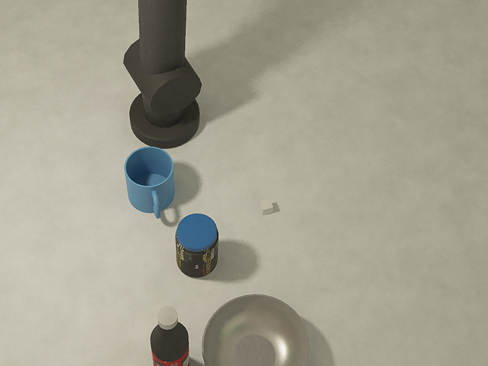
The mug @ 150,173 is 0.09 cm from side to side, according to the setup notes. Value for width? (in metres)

Roughly 0.09 metres. The 0.09 cm figure must have the wrong number or unit.

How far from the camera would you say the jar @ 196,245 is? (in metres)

1.39 metres

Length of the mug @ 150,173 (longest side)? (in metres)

0.13 metres

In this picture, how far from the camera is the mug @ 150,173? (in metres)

1.59 metres

